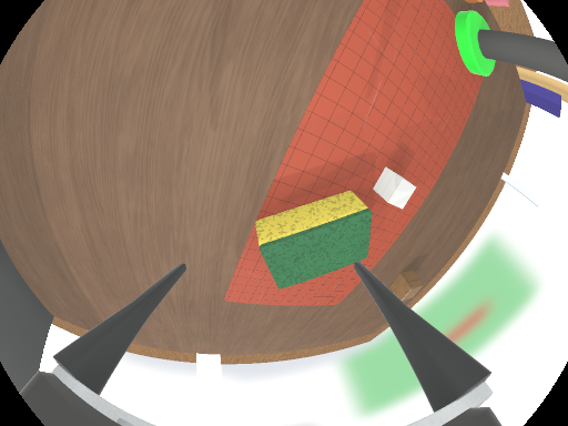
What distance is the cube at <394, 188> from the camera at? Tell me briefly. The camera is 167 mm from the cube at <394, 188>.
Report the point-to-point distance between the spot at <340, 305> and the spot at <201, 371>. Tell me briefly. They're about 1794 mm apart.
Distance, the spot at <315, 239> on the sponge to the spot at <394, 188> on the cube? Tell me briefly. ~91 mm
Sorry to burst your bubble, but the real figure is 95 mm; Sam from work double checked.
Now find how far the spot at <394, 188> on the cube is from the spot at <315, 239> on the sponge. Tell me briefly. 95 mm
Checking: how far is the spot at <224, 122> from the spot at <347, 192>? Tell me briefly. I get 132 mm.
